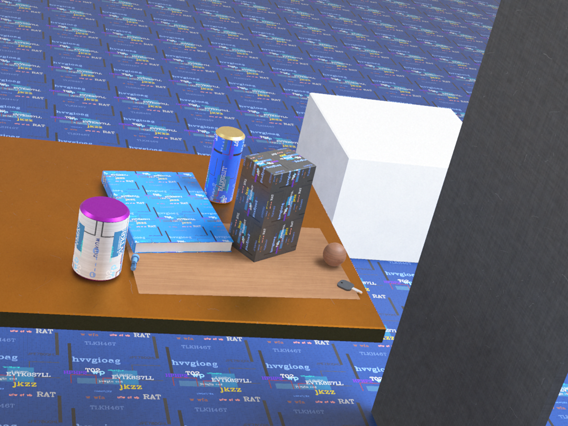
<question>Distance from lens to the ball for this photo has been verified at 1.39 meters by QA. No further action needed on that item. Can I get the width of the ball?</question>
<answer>0.03 meters</answer>
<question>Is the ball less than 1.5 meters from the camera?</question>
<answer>Yes</answer>
